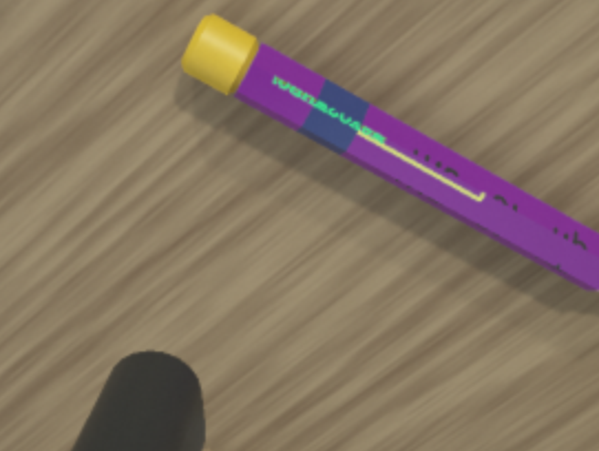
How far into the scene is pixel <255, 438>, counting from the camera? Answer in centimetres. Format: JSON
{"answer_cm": 17.2}
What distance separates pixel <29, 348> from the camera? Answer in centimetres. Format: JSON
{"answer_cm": 16.8}
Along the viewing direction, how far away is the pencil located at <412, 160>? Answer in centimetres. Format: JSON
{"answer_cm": 14}
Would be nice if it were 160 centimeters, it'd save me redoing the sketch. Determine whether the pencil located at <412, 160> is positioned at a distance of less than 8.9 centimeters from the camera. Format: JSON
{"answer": false}
